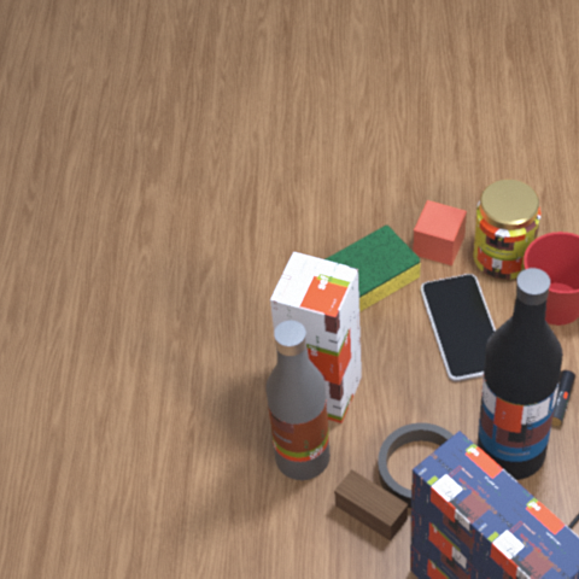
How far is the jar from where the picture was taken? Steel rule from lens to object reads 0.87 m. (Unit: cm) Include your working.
Distance from the camera = 87.0 cm (given)
So the depth is 87.0 cm.
